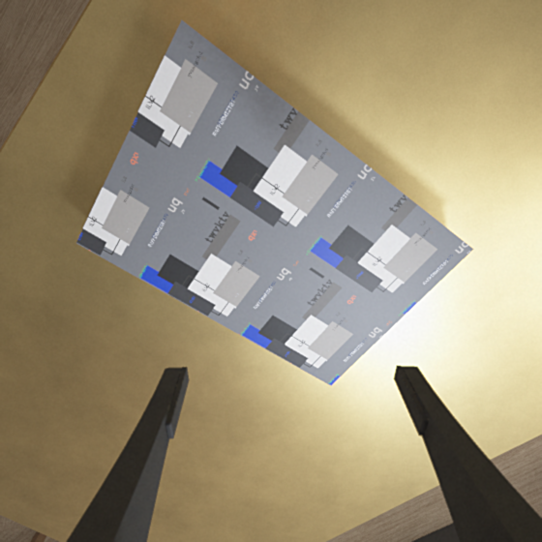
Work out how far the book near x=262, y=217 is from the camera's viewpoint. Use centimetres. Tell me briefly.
Its depth is about 21.7 centimetres.
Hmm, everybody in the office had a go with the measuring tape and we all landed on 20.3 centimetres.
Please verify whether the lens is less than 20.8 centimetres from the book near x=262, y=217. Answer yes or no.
yes
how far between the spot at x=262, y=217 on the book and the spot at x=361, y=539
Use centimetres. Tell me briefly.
It comes to 223.5 centimetres.
